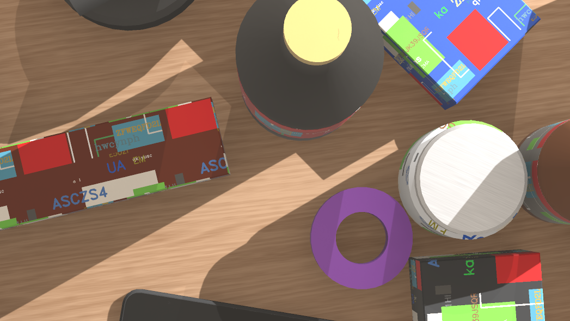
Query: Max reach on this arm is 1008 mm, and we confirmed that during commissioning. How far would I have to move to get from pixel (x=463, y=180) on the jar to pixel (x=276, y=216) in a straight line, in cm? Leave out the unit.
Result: 14.5
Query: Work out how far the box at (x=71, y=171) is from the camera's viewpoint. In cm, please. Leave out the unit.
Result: 99.2
